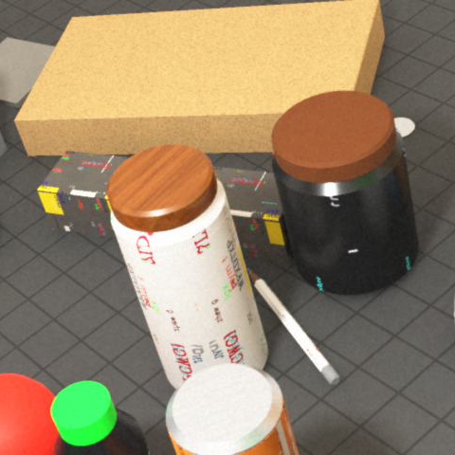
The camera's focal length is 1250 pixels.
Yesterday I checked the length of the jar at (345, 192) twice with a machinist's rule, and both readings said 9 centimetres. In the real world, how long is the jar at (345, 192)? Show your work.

Actual size = 9.0 cm (given)
So the length is 9.0 cm.
